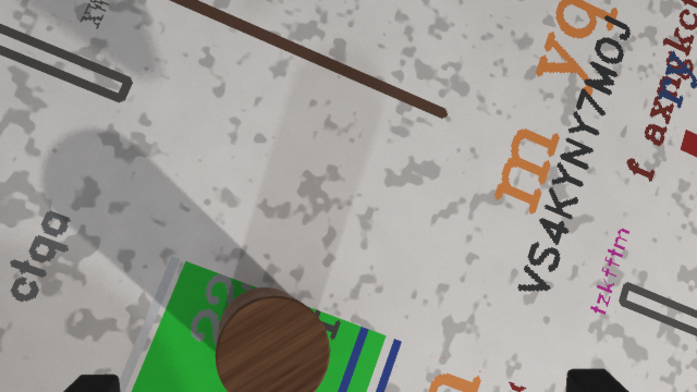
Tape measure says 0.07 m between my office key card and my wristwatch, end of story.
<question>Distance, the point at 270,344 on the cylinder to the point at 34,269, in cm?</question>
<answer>9.7</answer>
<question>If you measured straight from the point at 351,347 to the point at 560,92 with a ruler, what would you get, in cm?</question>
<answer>13.9</answer>
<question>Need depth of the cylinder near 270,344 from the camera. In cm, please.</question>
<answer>17.8</answer>
